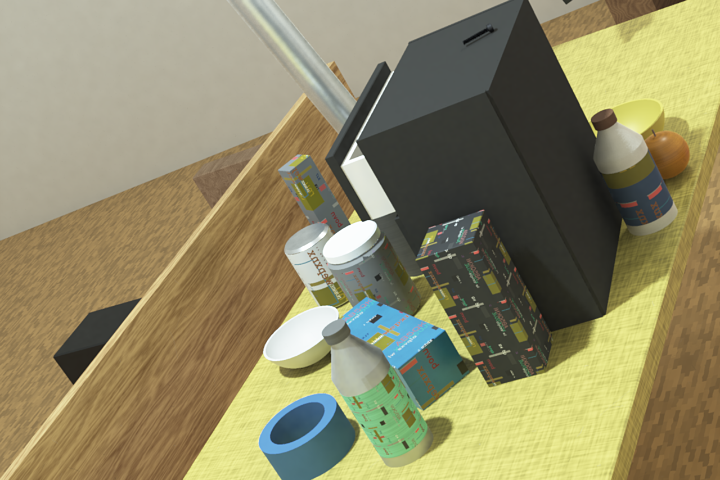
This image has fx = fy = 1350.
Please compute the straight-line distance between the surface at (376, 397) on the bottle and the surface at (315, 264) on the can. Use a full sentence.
The segment joining the surface at (376, 397) on the bottle and the surface at (315, 264) on the can has a length of 0.47 m.
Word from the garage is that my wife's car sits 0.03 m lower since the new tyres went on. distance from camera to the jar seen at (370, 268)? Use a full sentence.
Measured from the camera, the jar seen at (370, 268) is 1.77 m away.
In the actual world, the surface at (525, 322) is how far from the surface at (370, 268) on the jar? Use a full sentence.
A string stretched from the surface at (370, 268) on the jar to the surface at (525, 322) would measure 0.31 m.
